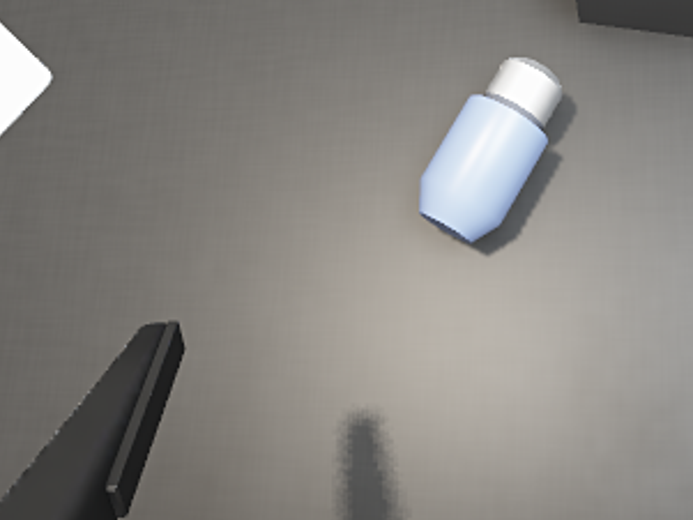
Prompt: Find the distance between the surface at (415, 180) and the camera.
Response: 231 millimetres

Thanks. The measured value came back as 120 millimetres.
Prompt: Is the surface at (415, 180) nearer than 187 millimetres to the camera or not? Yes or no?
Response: Yes

